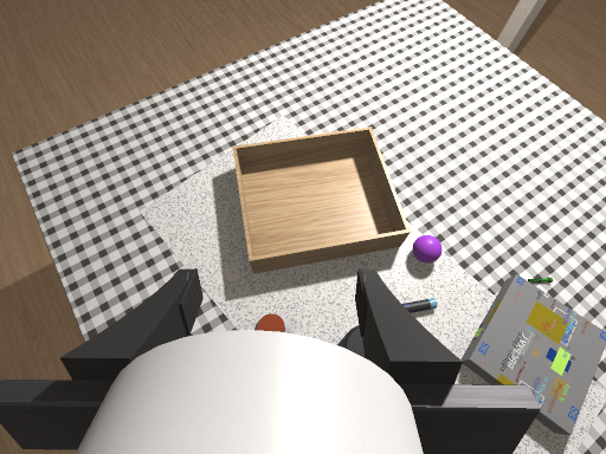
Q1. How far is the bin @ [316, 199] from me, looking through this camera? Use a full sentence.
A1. Along the camera's viewing axis, the bin @ [316, 199] is 581 mm out.

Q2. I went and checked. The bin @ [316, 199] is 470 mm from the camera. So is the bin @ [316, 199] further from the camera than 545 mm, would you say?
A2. nope

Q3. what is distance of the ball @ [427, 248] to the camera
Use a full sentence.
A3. The distance from the camera to the ball @ [427, 248] is 409 mm.

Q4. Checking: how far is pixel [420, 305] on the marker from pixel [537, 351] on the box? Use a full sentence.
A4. Measured in 3D, the distance from pixel [420, 305] on the marker to pixel [537, 351] on the box is 126 mm.

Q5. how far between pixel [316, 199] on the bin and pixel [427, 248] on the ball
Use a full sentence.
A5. From pixel [316, 199] on the bin to pixel [427, 248] on the ball it is 156 mm.

